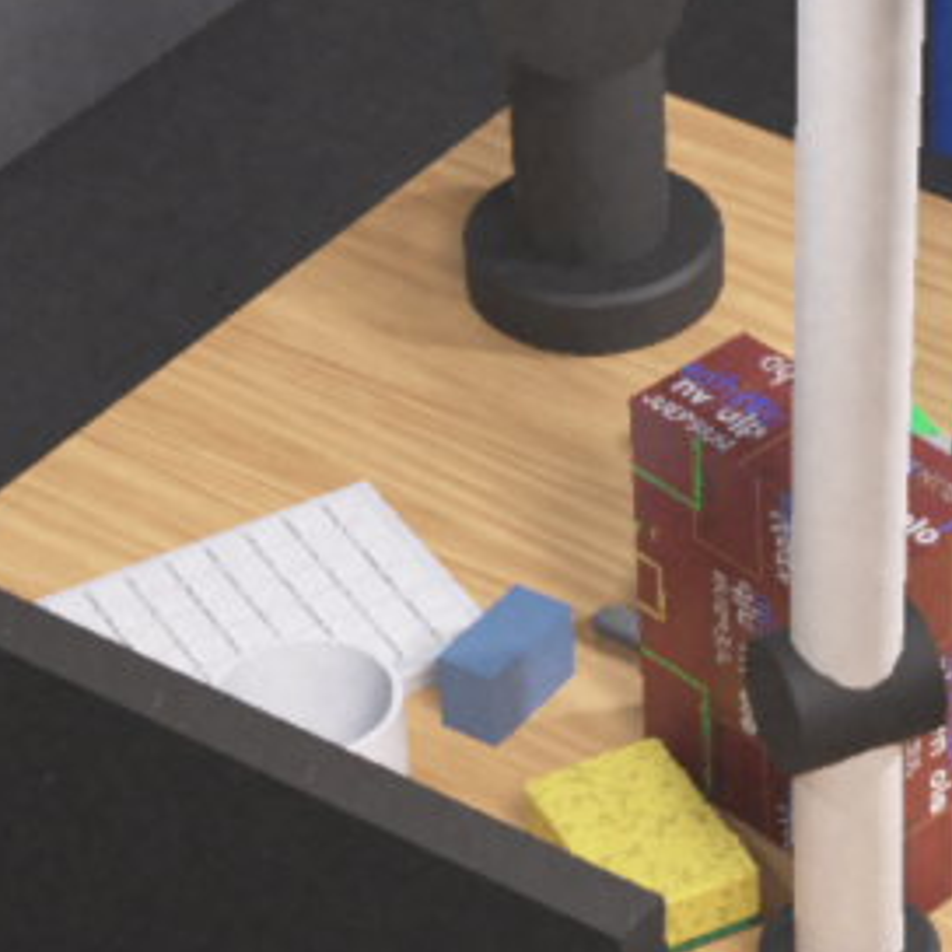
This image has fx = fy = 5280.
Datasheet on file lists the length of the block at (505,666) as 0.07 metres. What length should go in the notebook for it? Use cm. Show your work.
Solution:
Actual size: about 7.0 cm (from the question)
No estimate is needed, so the answer is 7.0 cm.
